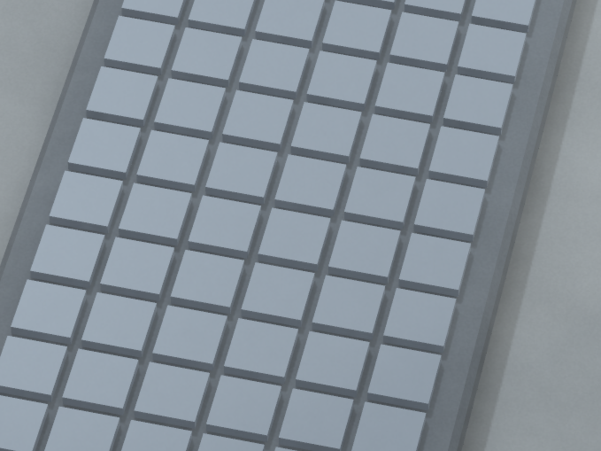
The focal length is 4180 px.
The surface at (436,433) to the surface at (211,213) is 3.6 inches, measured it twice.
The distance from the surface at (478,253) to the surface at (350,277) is 1.4 inches.
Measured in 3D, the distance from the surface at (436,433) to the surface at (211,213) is 3.6 inches.
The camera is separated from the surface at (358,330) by 42.9 inches.
